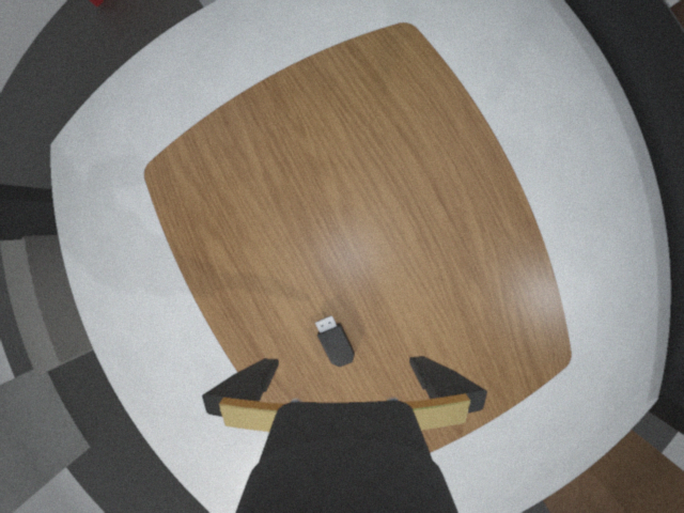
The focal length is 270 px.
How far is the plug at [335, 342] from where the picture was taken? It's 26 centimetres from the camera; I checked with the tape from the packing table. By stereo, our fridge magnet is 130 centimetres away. 26 centimetres
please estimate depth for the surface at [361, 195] 26.1 centimetres
